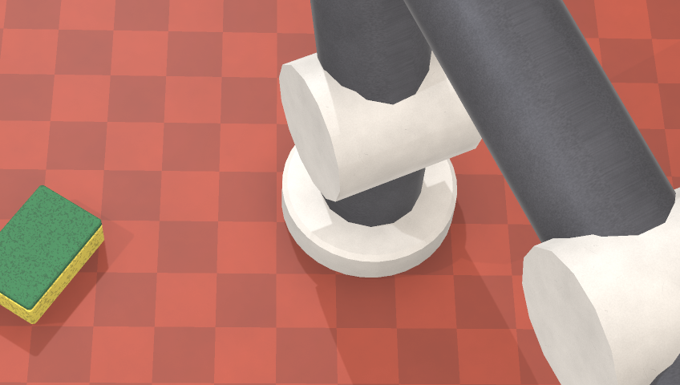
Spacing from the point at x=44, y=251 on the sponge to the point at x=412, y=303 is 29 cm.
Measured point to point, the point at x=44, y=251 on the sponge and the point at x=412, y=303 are 29 cm apart.
